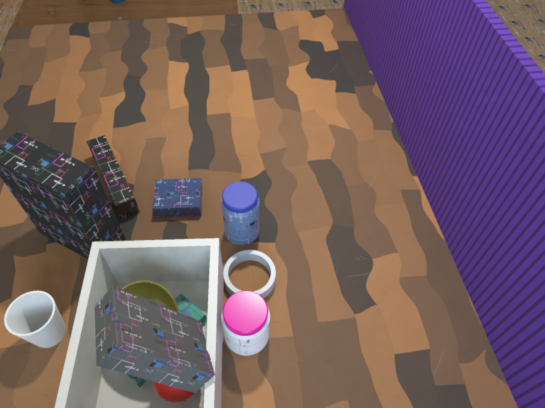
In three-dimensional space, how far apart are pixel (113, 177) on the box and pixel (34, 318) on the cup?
295 mm
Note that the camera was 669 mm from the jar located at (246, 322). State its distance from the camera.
669 mm
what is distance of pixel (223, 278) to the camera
810 mm
